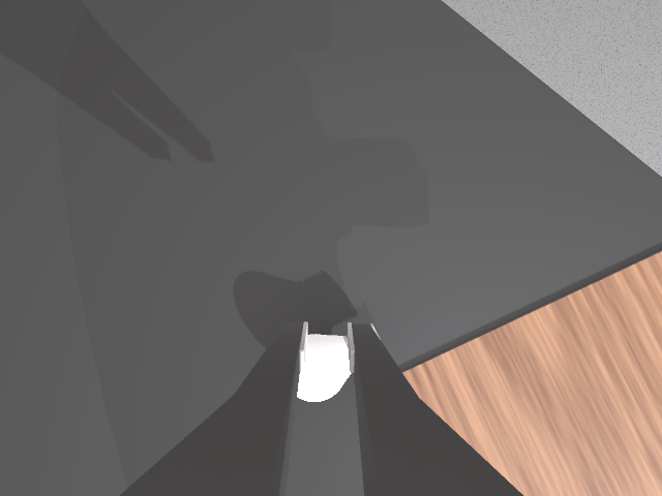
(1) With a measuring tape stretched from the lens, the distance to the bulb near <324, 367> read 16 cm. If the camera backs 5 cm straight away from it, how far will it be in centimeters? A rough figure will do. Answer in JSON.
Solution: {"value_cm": 21}
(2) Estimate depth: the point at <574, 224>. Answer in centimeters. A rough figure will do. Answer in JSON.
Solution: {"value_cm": 19}
